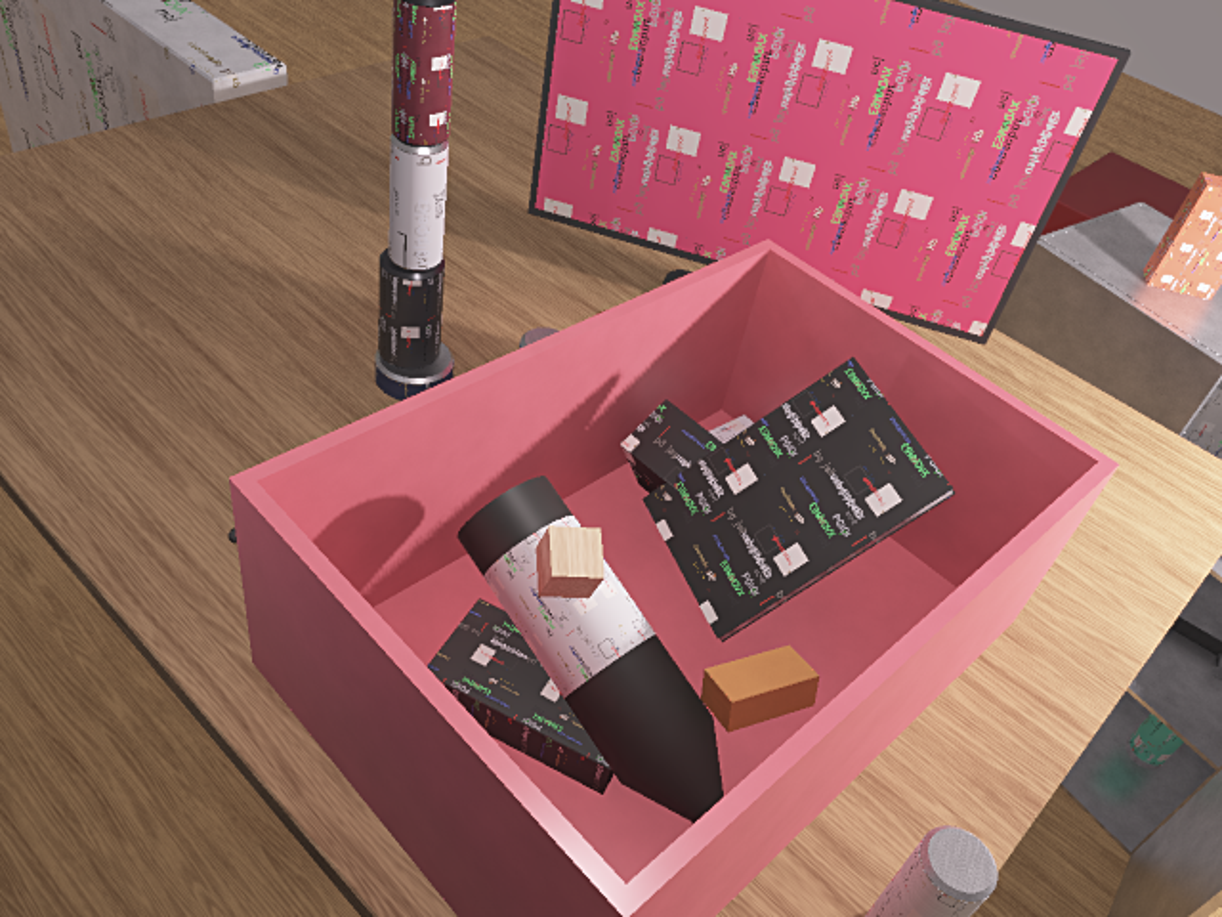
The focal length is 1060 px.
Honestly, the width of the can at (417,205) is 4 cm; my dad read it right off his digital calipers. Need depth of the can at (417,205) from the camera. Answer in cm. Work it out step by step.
Real size = 4.0 cm, as given
Endpoints: (390, 202), (443, 202)
Apparent size = 443 - 390 = 53 px
Depth = focal length * real size / apparent size = 1060 * 4.0 / 53 = 80.0 cm
